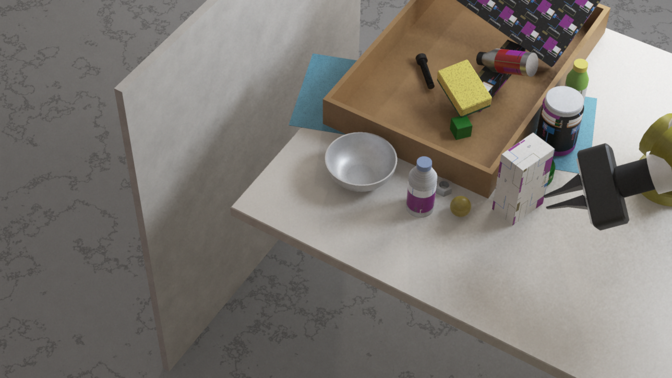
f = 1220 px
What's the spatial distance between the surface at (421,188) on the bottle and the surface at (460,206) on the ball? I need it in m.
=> 0.1 m
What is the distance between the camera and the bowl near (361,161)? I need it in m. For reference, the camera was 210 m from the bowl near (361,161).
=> That 210 m doesn't fit this picture. I'd estimate 2.56 m.
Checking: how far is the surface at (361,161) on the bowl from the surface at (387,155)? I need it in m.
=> 0.06 m
